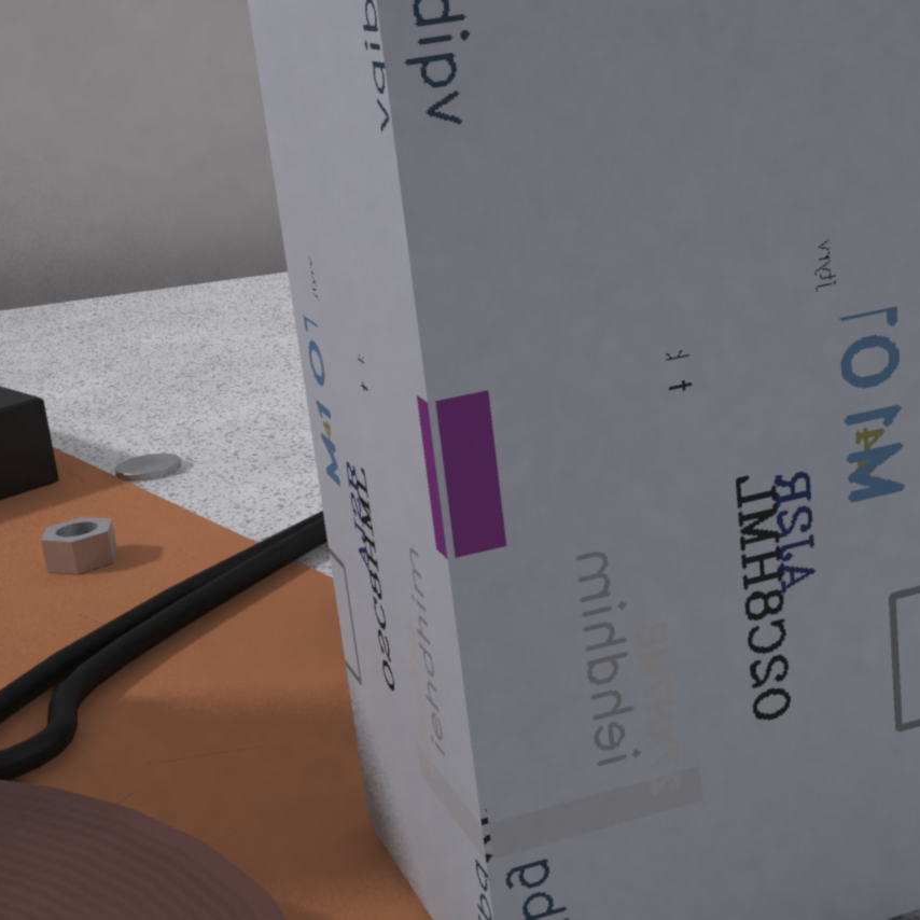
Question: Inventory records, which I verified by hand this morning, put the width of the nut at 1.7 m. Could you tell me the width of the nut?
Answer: 1.7 m can't be right. It looks like about 1.7cm.

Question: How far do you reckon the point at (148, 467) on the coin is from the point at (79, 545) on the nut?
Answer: Roughly 7.7cm.

